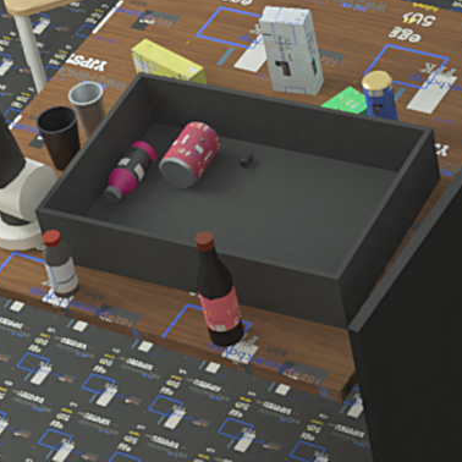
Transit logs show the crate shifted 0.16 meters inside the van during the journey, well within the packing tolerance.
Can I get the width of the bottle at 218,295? 0.06 meters
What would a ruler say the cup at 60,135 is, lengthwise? 0.1 meters
